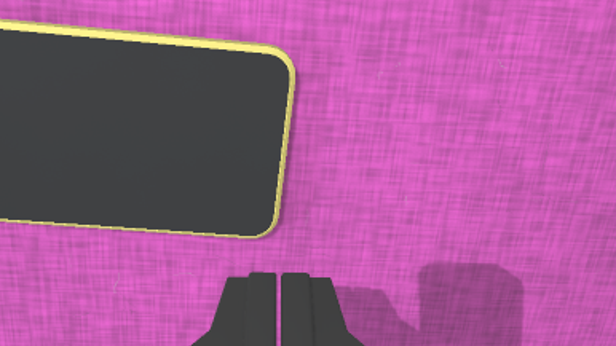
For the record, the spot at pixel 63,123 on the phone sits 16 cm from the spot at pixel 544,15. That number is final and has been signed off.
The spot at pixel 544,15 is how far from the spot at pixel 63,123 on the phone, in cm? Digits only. 16
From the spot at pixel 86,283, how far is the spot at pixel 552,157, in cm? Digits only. 17.6
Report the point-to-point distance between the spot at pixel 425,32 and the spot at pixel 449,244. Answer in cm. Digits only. 8.1
